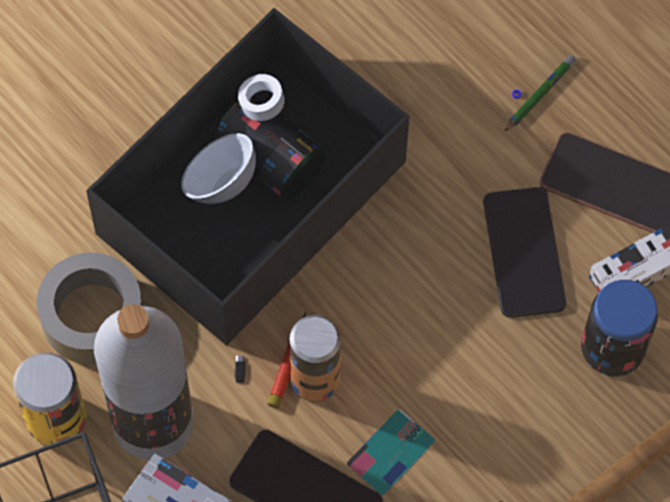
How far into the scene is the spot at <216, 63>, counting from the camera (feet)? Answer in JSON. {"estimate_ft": 9}
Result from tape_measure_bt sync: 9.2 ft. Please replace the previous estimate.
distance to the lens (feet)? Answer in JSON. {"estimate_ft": 9.2}
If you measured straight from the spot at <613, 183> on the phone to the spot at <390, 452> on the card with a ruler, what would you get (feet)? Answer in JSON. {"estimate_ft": 1.4}
